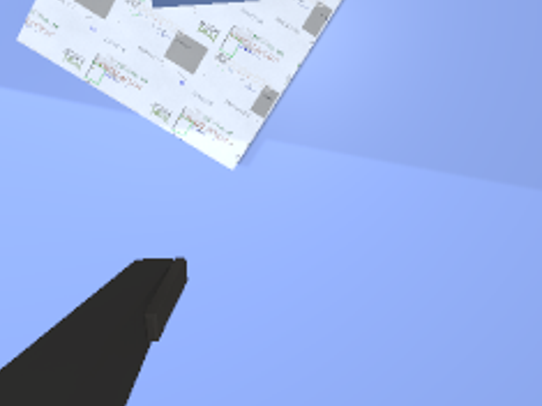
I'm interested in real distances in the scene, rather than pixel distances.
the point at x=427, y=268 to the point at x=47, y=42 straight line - 27 centimetres.
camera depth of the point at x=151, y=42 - 39.1 centimetres.
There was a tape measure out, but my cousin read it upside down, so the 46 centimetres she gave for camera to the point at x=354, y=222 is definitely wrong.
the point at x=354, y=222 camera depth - 42.9 centimetres.
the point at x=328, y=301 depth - 45.4 centimetres.
